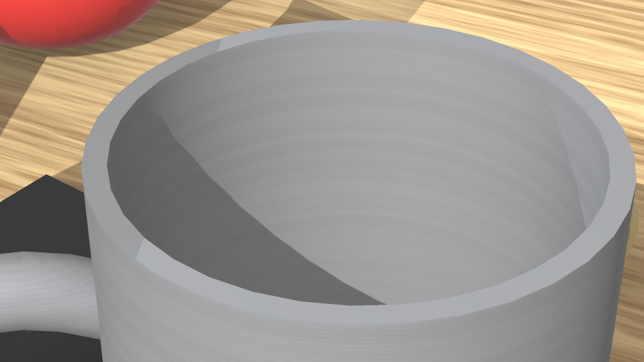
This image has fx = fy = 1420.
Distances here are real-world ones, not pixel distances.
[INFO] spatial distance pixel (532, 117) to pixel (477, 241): 26 mm
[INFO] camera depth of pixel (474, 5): 425 mm
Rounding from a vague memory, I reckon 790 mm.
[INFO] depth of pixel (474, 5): 425 mm
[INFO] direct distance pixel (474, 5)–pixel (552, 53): 35 mm
